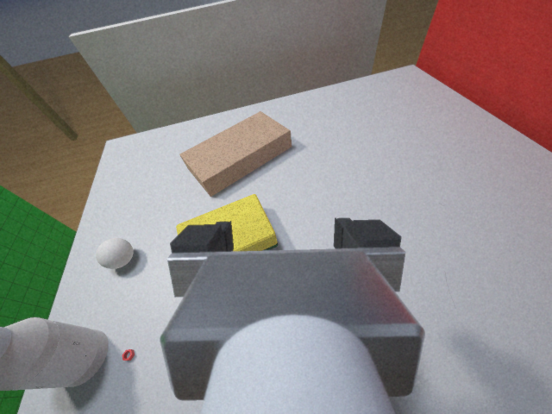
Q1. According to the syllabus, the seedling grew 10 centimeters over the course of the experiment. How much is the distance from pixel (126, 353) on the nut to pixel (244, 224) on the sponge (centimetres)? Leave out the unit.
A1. 18.4

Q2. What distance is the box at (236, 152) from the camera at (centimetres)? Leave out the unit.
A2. 36.5

